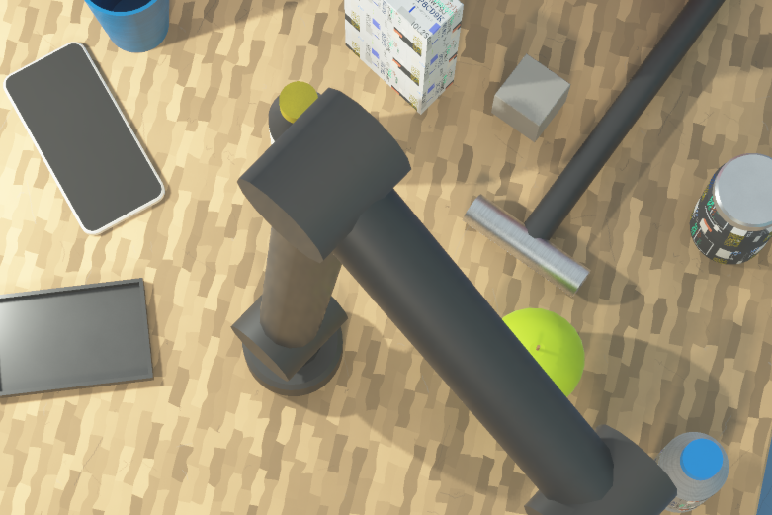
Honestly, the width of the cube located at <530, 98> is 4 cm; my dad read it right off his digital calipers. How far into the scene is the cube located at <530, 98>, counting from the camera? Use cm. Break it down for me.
True size = 4.0 cm (as stated)
Opposite edges: (506, 81), (555, 115)
Size in pixels = √((555 − 506)² + (115 − 81)²) = 60 px
Focal length ≈ 1960 px
Depth = focal length × true size ÷ size in pixels = 1960 × 4.0 ÷ 60 = 130.7 cm
